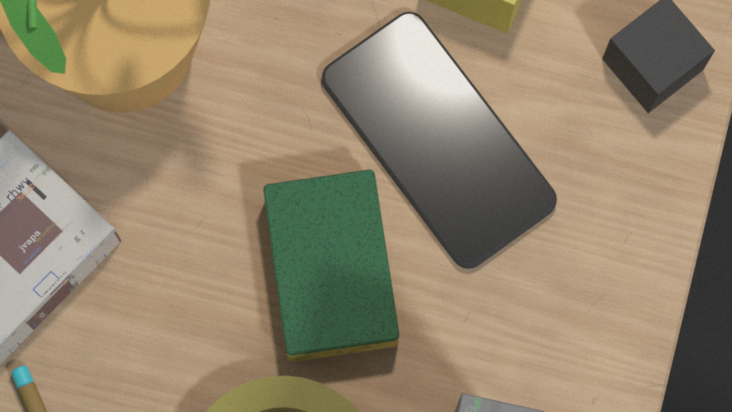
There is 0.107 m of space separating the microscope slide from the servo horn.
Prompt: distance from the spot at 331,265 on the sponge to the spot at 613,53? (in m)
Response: 0.204 m.

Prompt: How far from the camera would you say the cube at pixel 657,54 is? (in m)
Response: 1.196 m.

